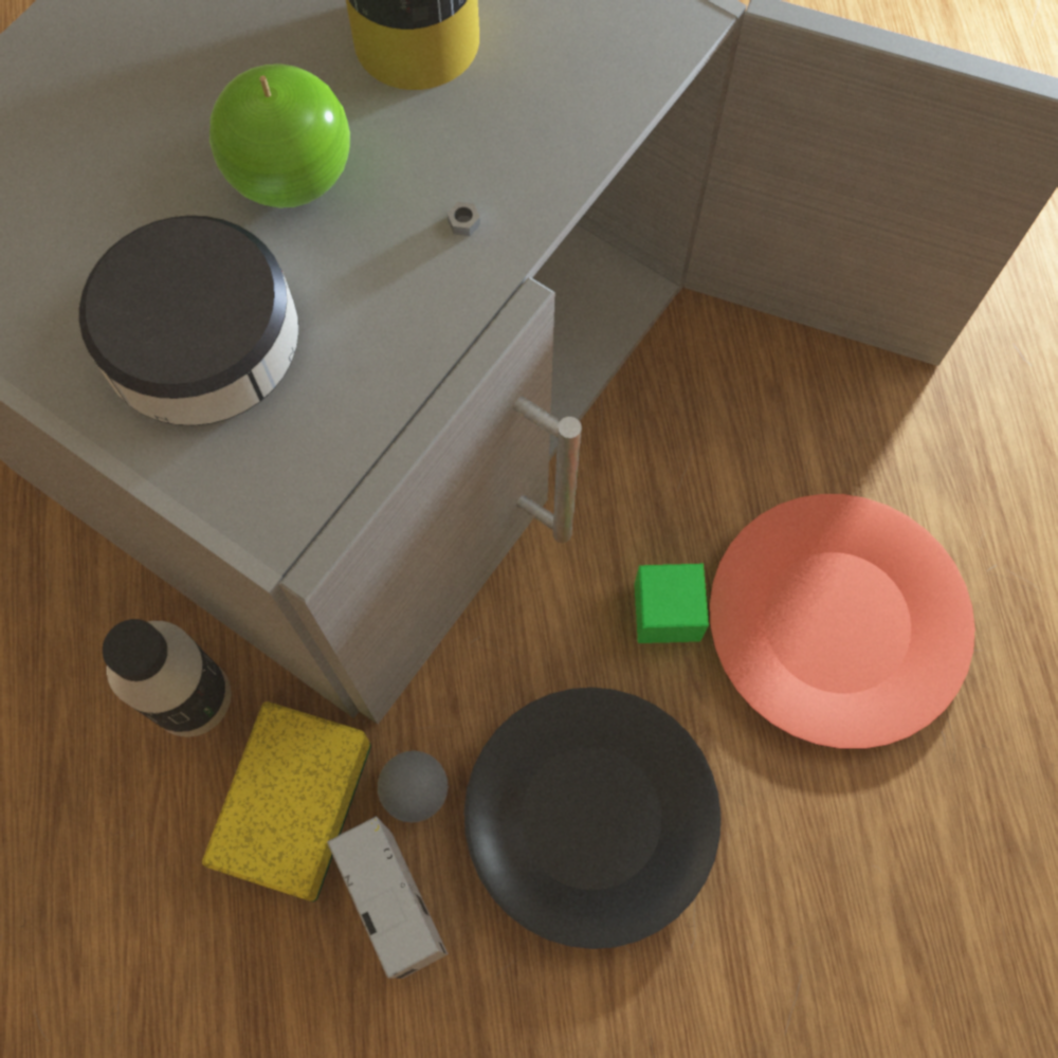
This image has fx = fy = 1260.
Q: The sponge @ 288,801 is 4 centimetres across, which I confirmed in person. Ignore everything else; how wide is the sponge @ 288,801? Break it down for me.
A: Real span ≈ 4.0 cm, as given
There's nothing to calculate: the width is 4.0 cm.
